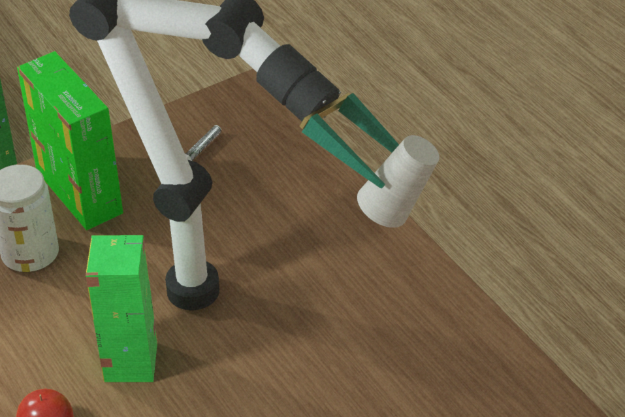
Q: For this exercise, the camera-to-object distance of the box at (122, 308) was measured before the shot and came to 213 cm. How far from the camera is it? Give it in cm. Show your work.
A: Distance = 213.0 cm, as given
There's nothing to calculate: the depth is 213.0 cm.
